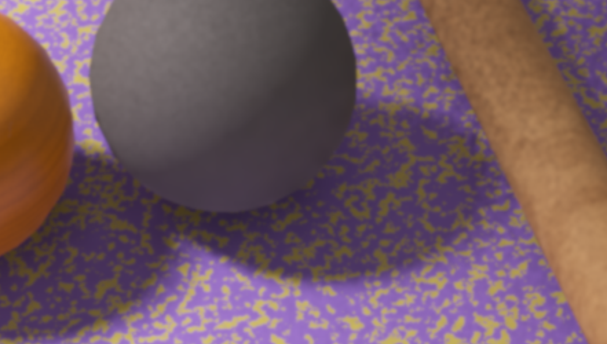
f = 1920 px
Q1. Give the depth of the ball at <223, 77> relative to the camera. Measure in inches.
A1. 17.7

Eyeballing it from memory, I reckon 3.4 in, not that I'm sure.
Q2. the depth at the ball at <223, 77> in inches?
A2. 17.7

